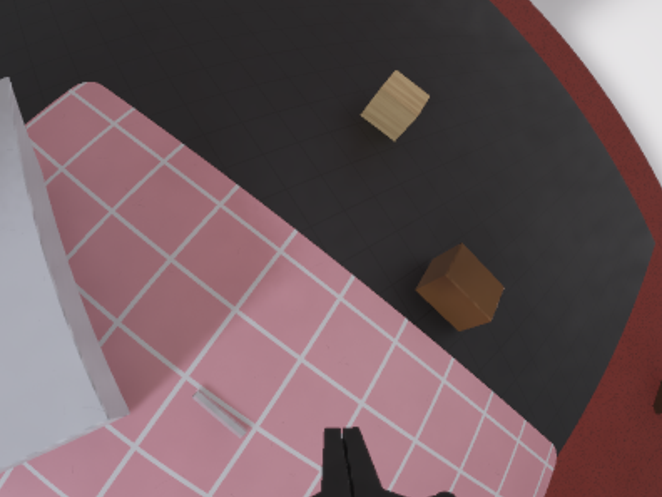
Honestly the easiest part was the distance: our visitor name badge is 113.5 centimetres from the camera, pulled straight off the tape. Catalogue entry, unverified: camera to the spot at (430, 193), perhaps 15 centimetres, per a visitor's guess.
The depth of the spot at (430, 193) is 34.6 centimetres.
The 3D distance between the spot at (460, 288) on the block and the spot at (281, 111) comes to 19.6 centimetres.
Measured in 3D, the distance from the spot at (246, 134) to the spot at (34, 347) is 22.2 centimetres.
